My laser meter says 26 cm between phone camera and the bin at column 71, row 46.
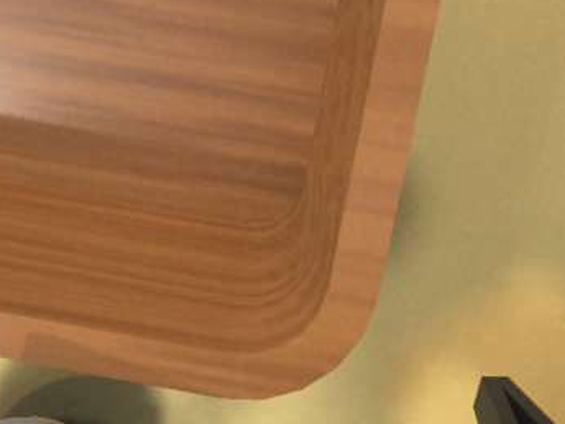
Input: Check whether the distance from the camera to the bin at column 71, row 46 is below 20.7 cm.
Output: no
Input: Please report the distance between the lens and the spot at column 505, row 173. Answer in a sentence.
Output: The depth of the spot at column 505, row 173 is 27.8 cm.
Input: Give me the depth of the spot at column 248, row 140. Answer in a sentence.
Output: The depth at the spot at column 248, row 140 is 26.9 cm.
